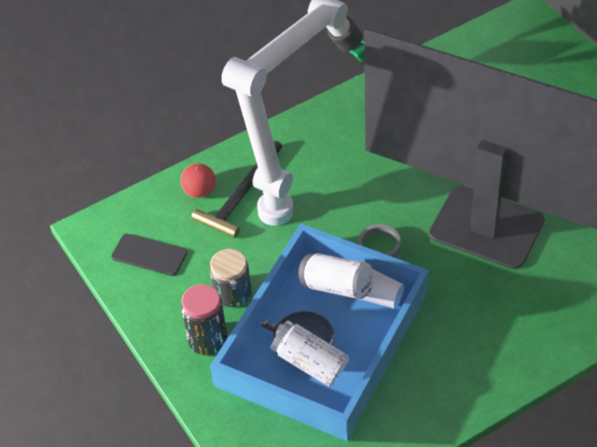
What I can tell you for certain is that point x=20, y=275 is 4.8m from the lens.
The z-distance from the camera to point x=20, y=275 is 4.8m.
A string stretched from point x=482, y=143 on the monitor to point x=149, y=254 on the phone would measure 0.9m.
